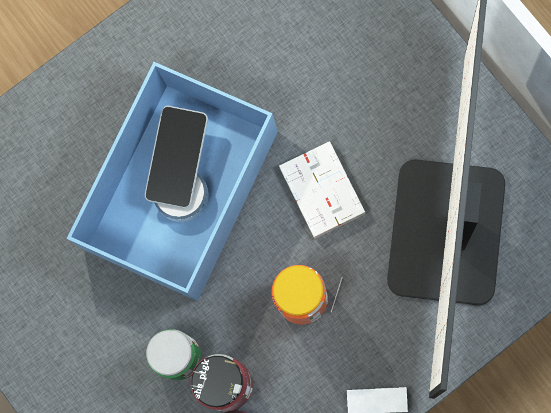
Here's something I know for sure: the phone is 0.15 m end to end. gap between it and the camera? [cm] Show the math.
Real size ≈ 15.0 cm (your figure)
Edge pixels: (166, 204), (185, 109)
Apparent size = √((185 - 166)² + (204 - 109)²) = 97 px
Focal length ≈ 1320 px
Depth = focal length · real size / apparent size = 1320 · 15.0 / 97 = 204.1 cm
